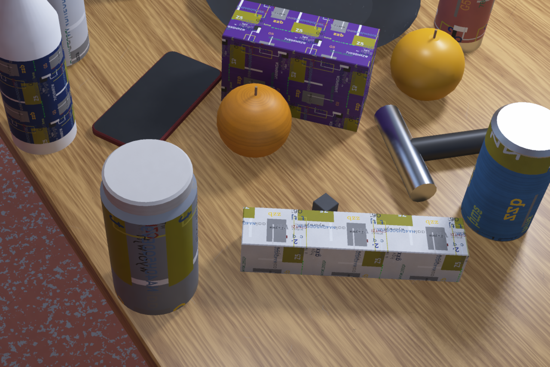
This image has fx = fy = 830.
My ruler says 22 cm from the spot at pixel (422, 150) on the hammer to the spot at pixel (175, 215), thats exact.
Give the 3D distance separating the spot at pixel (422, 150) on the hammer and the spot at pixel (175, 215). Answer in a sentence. Measured in 3D, the distance from the spot at pixel (422, 150) on the hammer to the spot at pixel (175, 215) is 22 cm.
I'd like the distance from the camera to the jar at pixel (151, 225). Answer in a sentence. Seen from the camera, the jar at pixel (151, 225) lies at a depth of 43.2 cm.
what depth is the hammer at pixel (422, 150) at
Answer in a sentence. The distance between the lens and the hammer at pixel (422, 150) is 58.6 cm.
